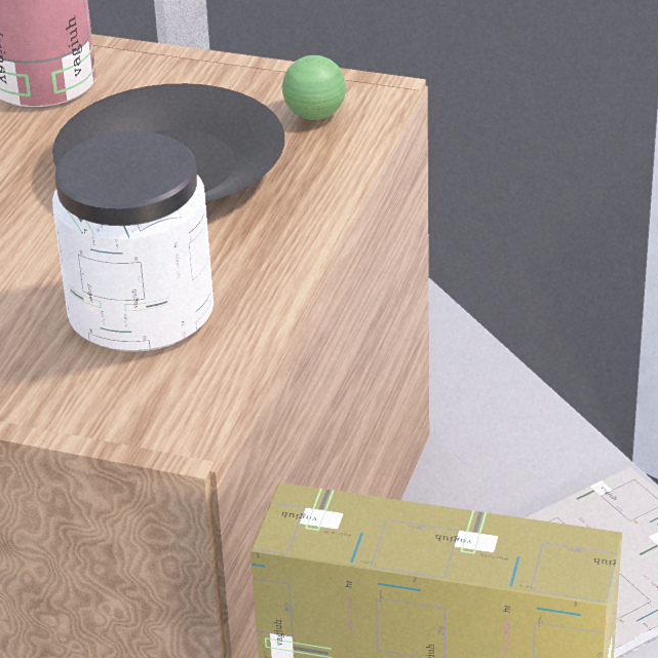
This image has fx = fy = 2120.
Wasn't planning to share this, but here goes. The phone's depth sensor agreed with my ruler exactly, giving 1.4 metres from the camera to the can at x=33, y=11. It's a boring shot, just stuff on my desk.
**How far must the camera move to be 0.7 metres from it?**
0.7 metres

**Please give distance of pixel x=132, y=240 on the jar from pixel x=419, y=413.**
~0.473 metres

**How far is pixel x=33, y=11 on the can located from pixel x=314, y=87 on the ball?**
~0.192 metres

